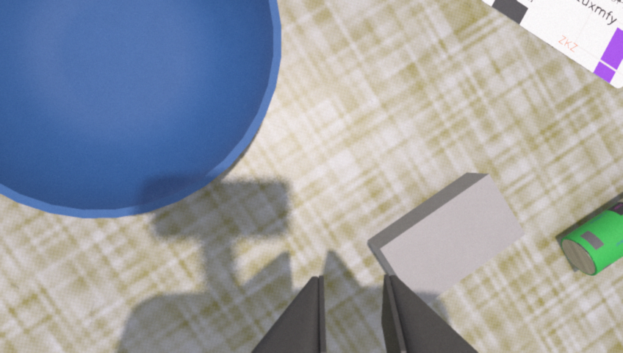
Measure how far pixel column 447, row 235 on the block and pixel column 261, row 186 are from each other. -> 0.084 m
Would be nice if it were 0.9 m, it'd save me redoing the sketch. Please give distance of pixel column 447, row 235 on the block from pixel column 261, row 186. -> 0.084 m
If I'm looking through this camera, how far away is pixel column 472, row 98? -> 0.228 m
